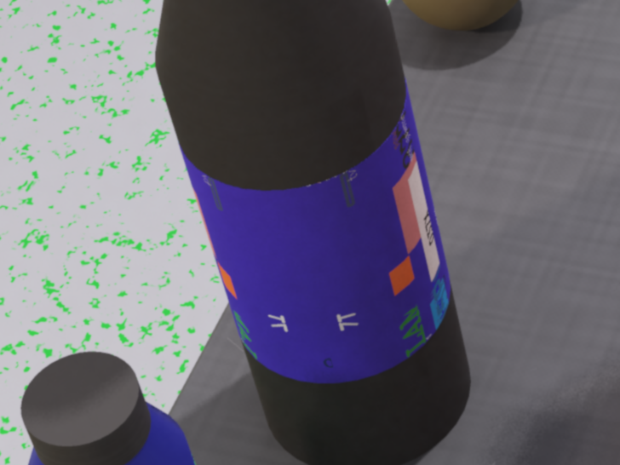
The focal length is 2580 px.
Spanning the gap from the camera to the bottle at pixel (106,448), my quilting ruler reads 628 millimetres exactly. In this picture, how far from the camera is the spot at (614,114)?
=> It's 795 millimetres away.
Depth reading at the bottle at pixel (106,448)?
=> The stated value is 628 millimetres.
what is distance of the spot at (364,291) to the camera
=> 666 millimetres.
